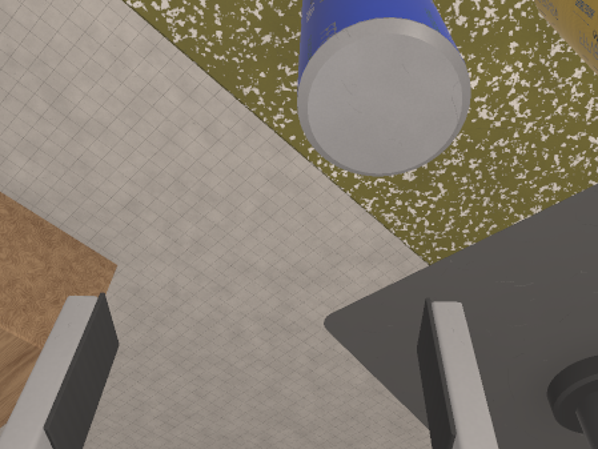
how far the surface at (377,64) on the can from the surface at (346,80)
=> The distance from the surface at (377,64) on the can to the surface at (346,80) is 12 millimetres.
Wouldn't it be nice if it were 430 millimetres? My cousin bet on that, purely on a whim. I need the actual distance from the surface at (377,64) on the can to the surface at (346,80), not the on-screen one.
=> The vector from the surface at (377,64) on the can to the surface at (346,80) has a length of 12 millimetres.
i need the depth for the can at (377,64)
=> Along the camera's viewing axis, the can at (377,64) is 206 millimetres out.
